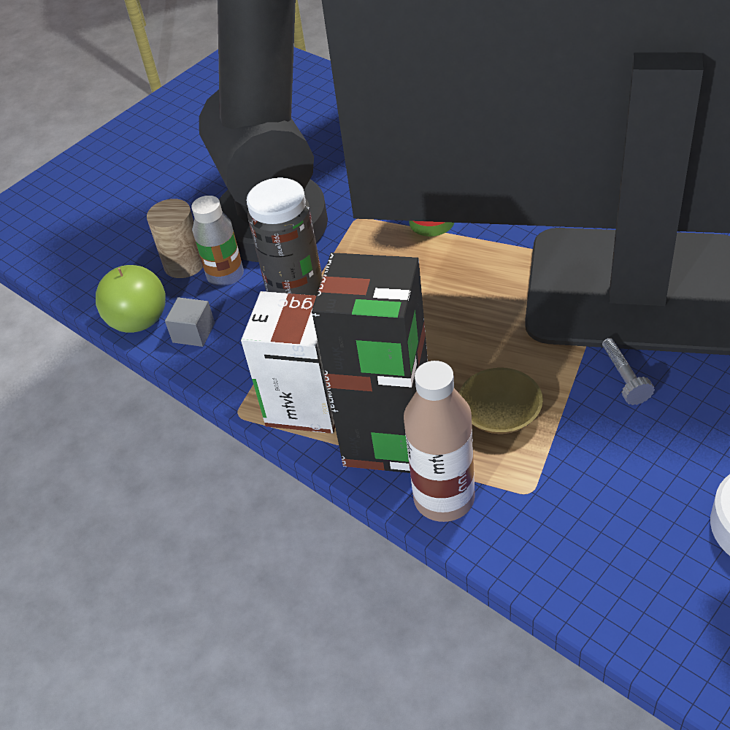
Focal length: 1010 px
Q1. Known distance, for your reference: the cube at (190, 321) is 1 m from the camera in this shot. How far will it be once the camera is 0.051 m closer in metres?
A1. It works out to 0.949 m.

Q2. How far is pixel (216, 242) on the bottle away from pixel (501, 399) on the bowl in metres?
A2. I get 0.335 m.

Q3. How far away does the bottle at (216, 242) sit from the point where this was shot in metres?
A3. The camera is 1.035 m from the bottle at (216, 242).

